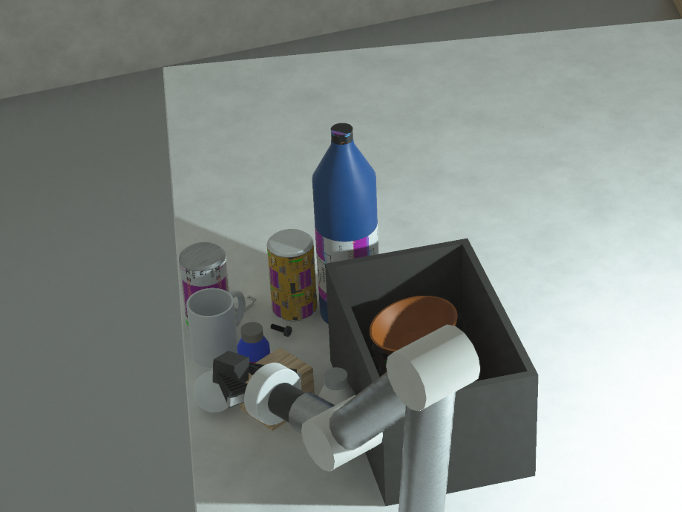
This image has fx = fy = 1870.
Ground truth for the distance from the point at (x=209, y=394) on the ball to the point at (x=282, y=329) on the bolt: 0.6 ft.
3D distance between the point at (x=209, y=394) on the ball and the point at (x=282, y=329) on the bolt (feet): 0.6
